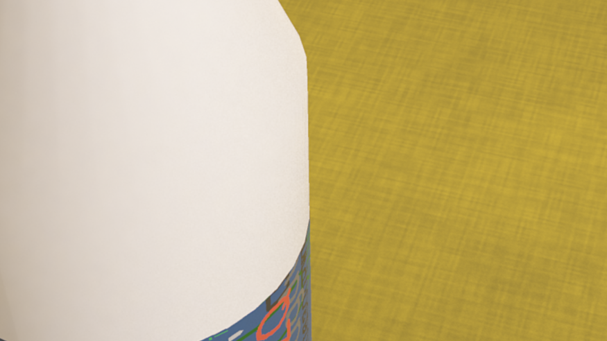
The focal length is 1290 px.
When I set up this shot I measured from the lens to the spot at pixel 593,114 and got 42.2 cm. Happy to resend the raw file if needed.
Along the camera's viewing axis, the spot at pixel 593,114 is 42.2 cm out.
